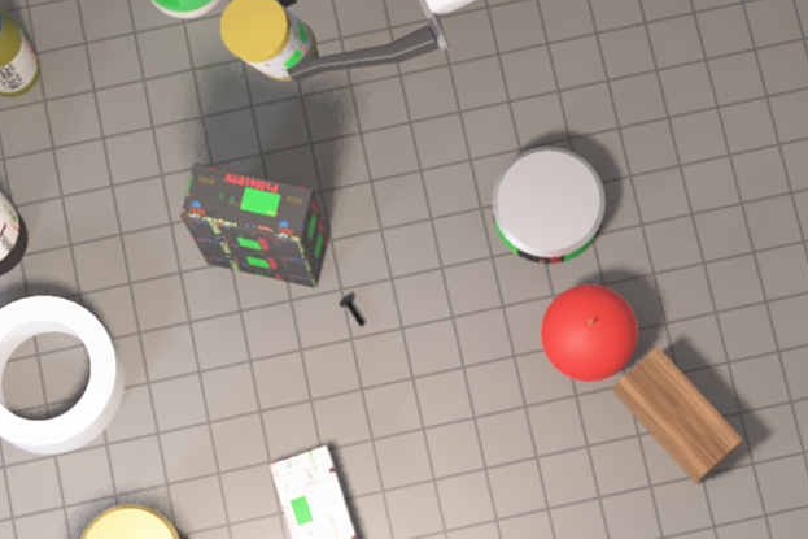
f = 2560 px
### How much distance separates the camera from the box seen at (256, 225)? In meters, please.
1.79 meters.

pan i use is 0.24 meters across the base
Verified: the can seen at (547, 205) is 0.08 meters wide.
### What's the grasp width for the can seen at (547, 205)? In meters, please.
0.08 meters.

